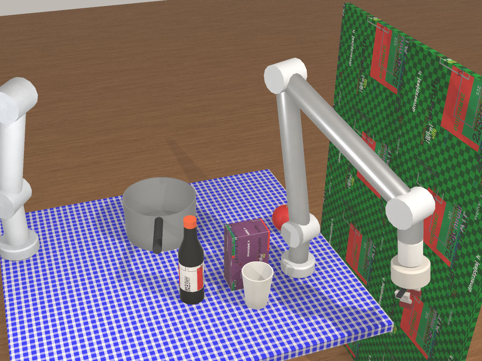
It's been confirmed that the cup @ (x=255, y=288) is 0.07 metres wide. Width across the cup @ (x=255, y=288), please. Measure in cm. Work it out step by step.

True span = 7.0 cm (your figure)
So the width is 7.0 cm.
